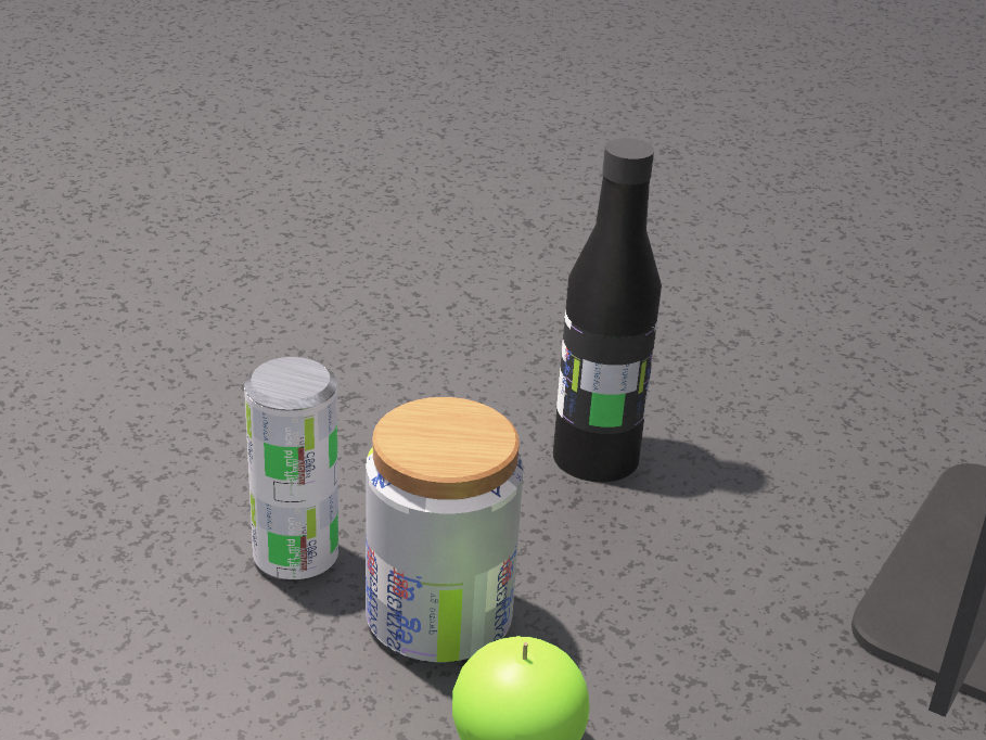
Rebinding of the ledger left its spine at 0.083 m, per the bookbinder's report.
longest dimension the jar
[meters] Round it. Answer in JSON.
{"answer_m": 0.15}
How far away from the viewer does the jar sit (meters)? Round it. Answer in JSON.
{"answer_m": 0.82}
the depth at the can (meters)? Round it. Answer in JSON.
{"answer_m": 0.88}
